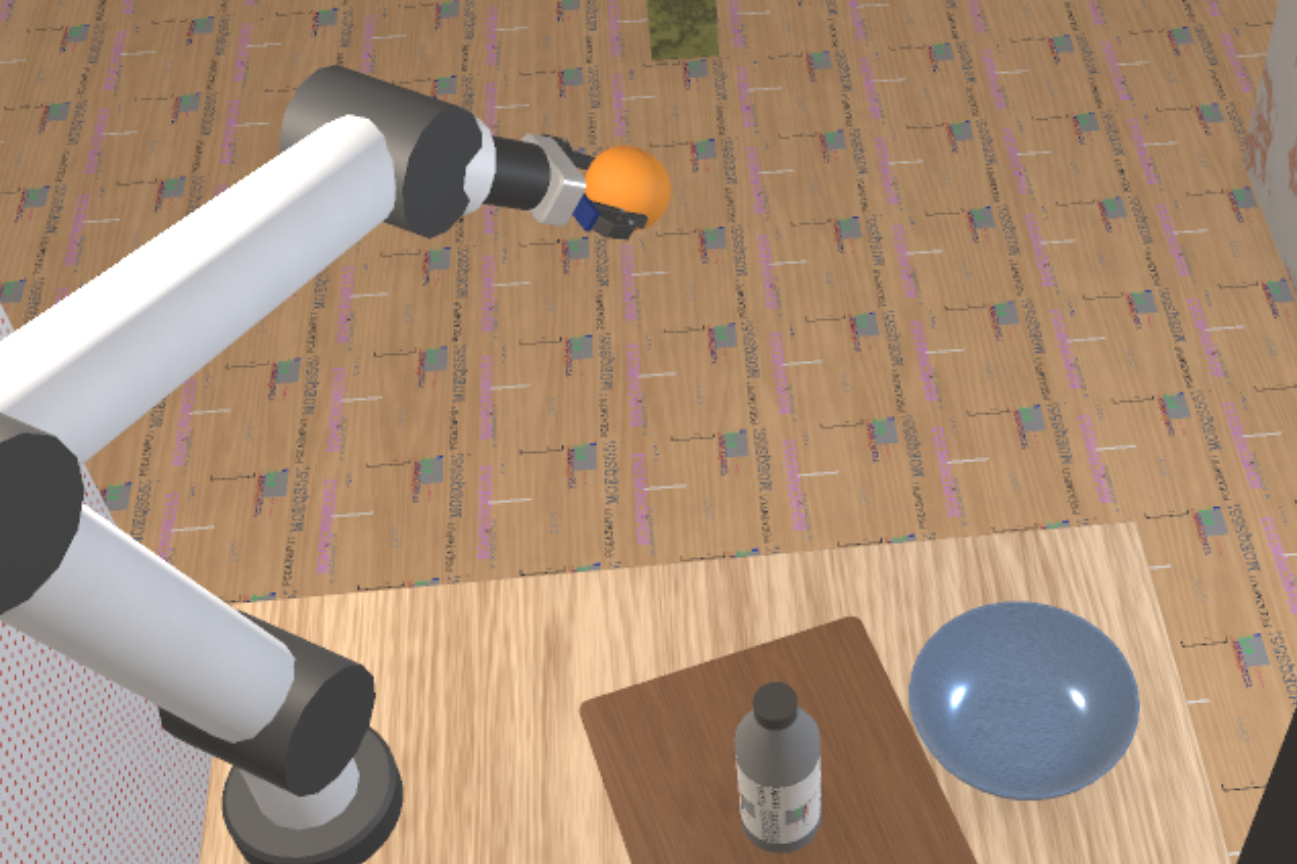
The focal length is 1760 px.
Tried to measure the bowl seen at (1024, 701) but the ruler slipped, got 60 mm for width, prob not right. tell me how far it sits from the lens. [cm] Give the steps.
Actual size ≈ 17.1 cm
Opposite edges: (909, 700), (1138, 700)
Size in the image = 1138 - 909 = 229 px
Distance from the camera = focal length · actual size / size in the image = 1760 · 17.1 / 229 = 131.4 cm
